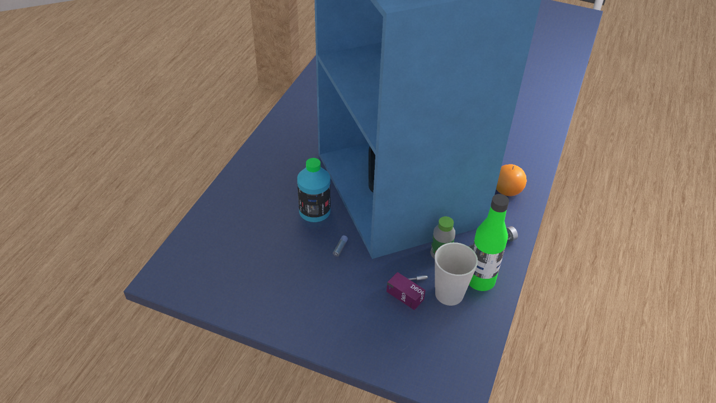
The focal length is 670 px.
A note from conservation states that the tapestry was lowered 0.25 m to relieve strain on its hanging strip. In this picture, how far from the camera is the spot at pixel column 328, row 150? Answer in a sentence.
The camera sees the spot at pixel column 328, row 150 at a depth of 1.6 m.

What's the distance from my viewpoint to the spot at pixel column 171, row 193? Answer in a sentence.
The z-distance from the camera to the spot at pixel column 171, row 193 is 2.66 m.

